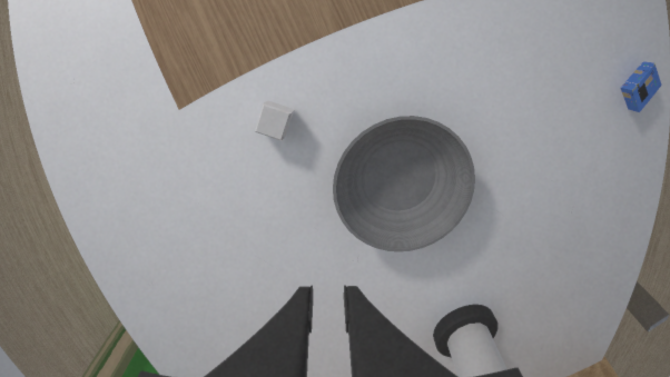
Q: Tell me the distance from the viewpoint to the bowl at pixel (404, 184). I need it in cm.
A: Approximately 31.3 cm
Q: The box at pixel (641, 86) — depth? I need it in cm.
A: Approximately 24.4 cm
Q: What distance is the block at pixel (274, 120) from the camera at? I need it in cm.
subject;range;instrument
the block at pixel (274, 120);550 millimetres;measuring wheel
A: 55 cm
